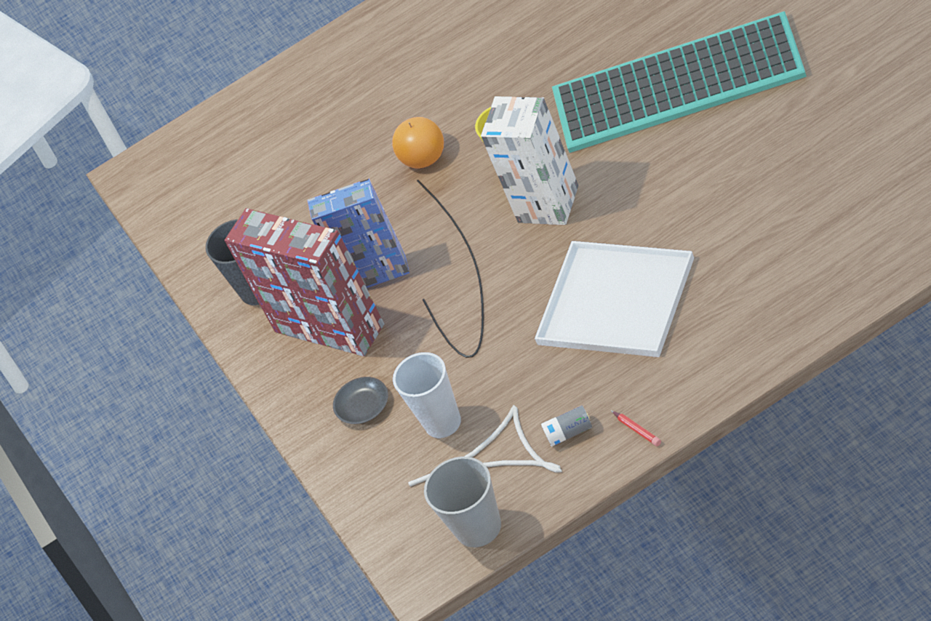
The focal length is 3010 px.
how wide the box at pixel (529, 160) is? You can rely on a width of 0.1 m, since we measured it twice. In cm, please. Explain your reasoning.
Real size = 10.0 cm (your figure)
There's nothing to calculate: the width is 10.0 cm.
